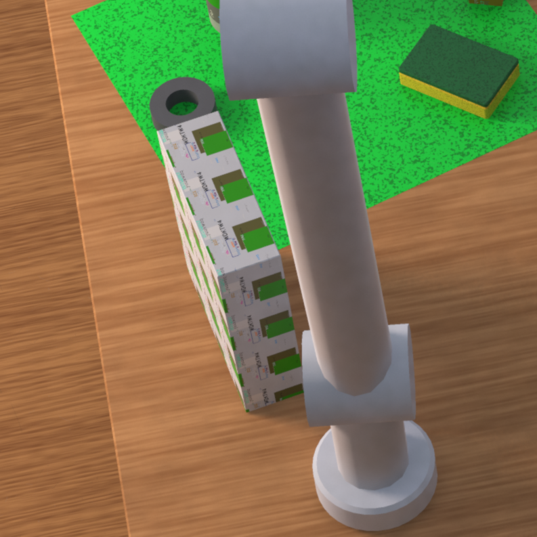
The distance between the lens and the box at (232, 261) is 3.02 m.
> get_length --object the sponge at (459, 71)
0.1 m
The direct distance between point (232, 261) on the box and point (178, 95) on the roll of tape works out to 0.4 m.
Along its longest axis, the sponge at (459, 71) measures 0.1 m.
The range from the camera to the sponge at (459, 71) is 3.28 m.
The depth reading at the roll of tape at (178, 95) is 3.31 m.
